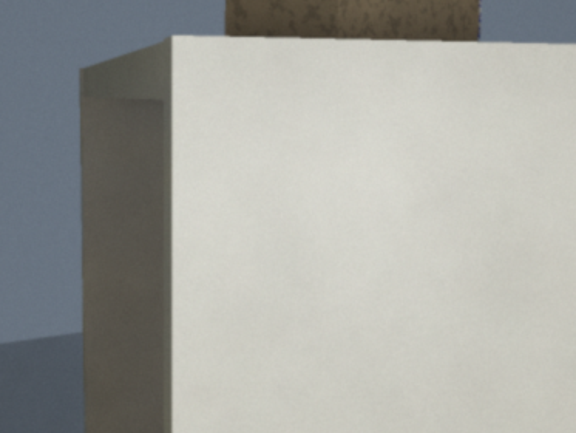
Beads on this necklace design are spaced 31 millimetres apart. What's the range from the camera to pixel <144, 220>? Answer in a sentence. Pixel <144, 220> is at a depth of 593 millimetres.
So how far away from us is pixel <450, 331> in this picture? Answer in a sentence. The distance from the camera to pixel <450, 331> is 294 millimetres.
